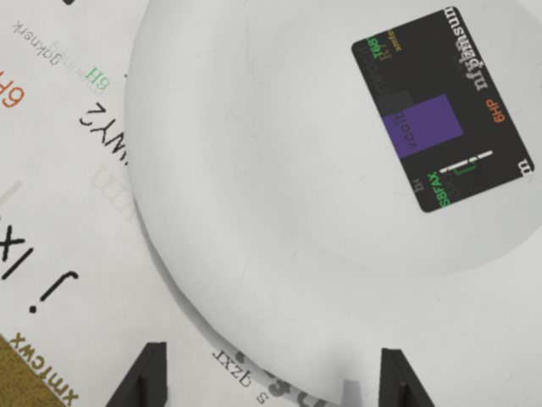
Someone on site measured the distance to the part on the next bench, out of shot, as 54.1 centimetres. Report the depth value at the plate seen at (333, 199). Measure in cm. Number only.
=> 18.7
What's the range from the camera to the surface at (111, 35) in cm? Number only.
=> 20.6
